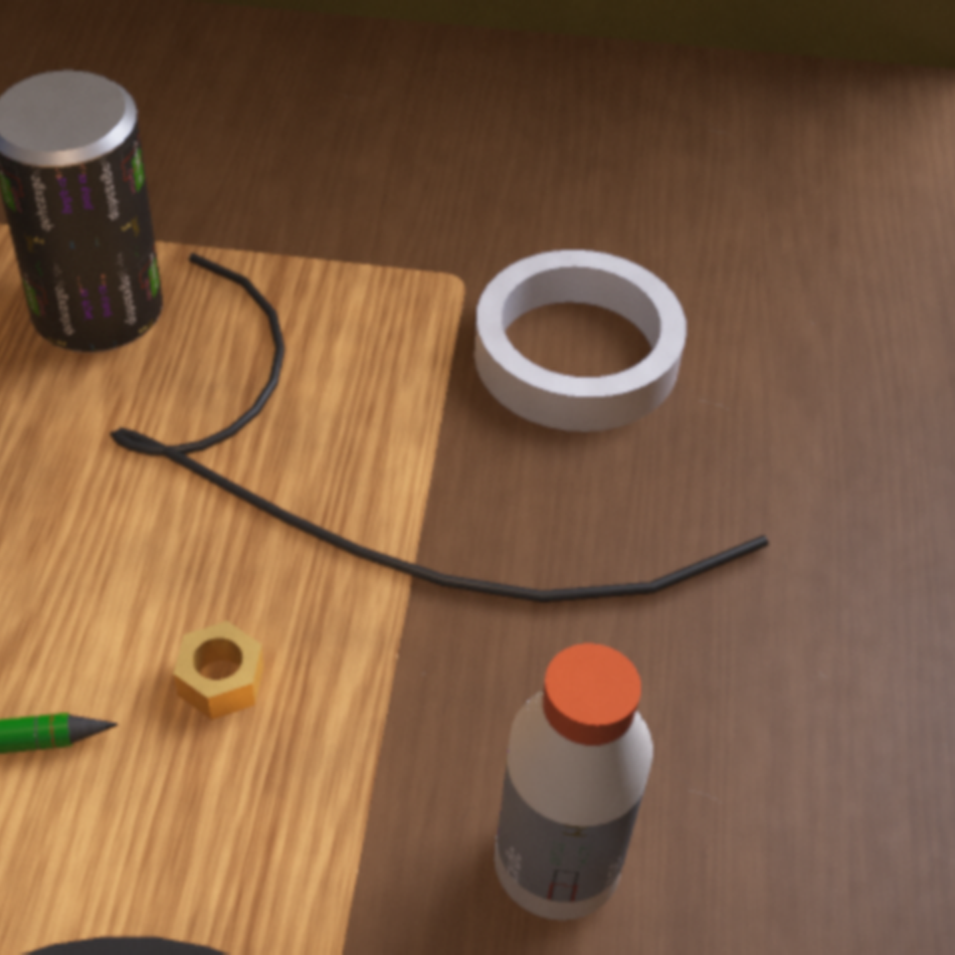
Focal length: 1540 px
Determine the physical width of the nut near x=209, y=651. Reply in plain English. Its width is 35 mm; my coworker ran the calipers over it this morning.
The span of the nut near x=209, y=651 from edge to edge is 35 mm.
